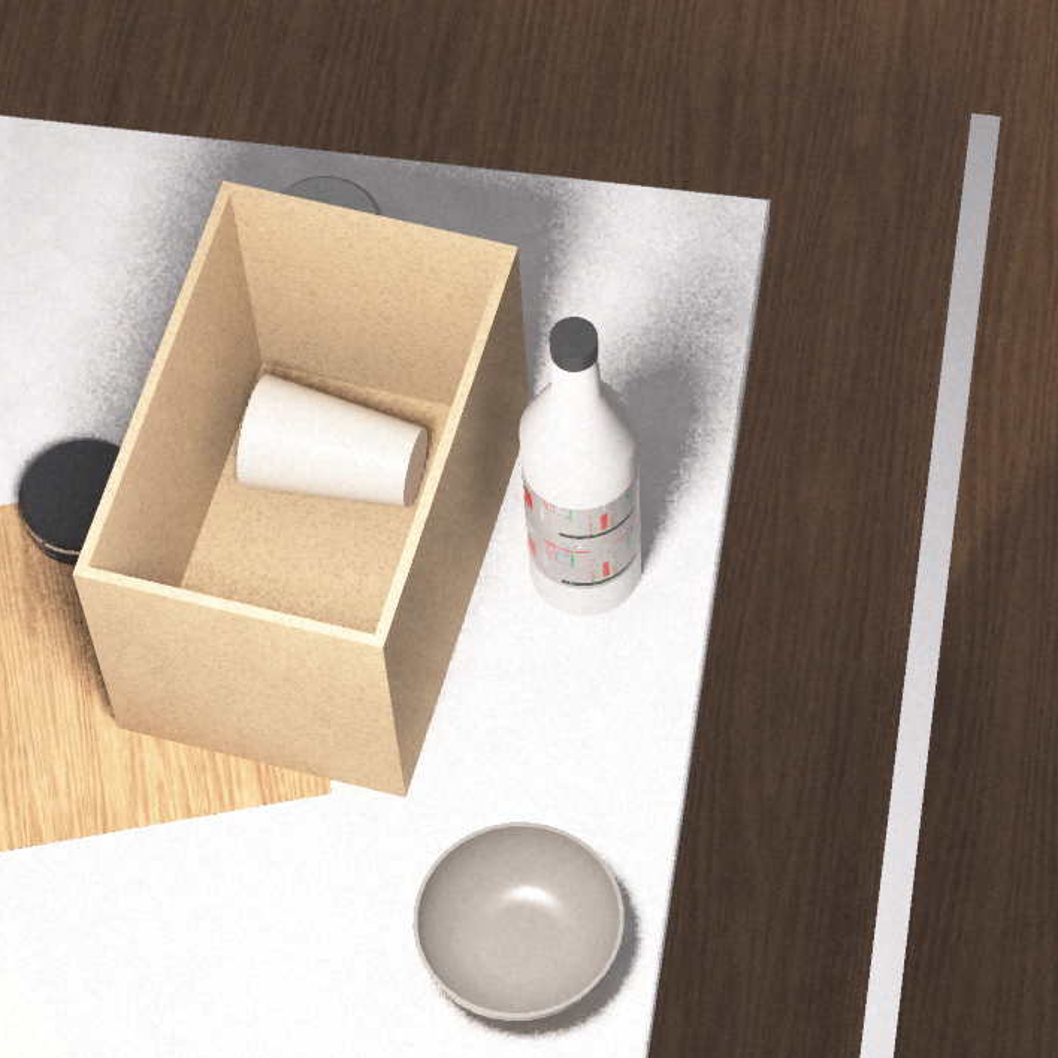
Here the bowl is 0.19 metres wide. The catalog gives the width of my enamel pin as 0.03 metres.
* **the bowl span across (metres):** 0.19
